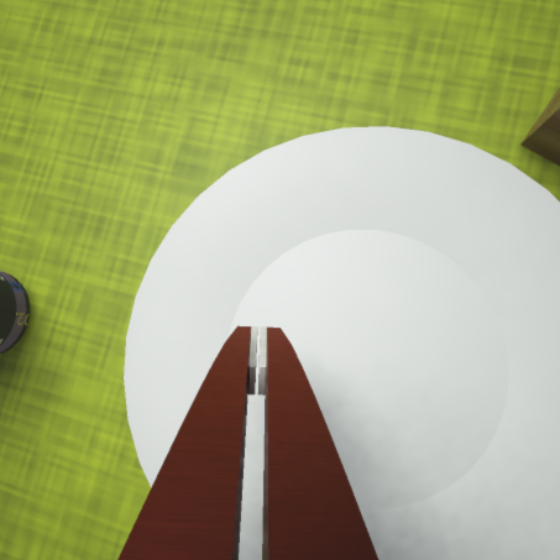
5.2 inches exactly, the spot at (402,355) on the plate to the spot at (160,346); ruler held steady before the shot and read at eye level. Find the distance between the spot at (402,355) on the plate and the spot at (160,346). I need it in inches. 5.2 inches
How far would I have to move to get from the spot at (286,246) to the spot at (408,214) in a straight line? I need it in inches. 2.7 inches
